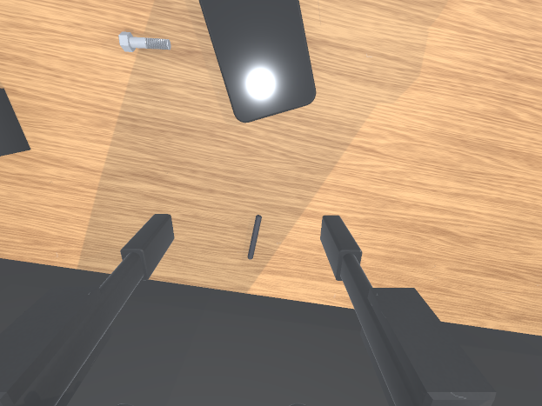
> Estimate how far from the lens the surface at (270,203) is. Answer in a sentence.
The camera sees the surface at (270,203) at a depth of 26.3 cm.
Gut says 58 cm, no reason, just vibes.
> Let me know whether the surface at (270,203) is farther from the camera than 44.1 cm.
no
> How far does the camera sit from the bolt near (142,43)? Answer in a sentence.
In camera coordinates, the bolt near (142,43) has a depth of 19.3 cm.
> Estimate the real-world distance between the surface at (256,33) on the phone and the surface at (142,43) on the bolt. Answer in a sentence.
Going straight from the surface at (256,33) on the phone to the surface at (142,43) on the bolt covers 9.3 cm.
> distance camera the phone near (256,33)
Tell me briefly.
The depth of the phone near (256,33) is 19.5 cm.
